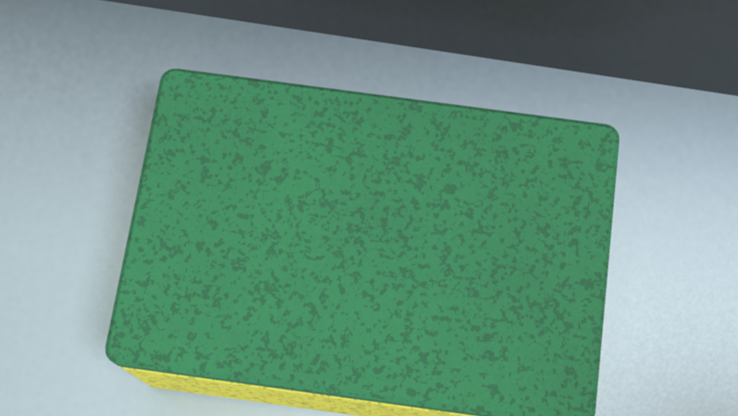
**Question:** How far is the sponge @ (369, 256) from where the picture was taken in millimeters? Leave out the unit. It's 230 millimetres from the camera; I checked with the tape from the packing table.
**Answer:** 230

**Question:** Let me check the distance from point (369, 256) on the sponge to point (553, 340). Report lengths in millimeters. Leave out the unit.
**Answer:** 40

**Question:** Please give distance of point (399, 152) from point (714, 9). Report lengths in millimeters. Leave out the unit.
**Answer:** 72

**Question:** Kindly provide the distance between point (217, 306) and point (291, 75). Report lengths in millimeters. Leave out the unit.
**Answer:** 77

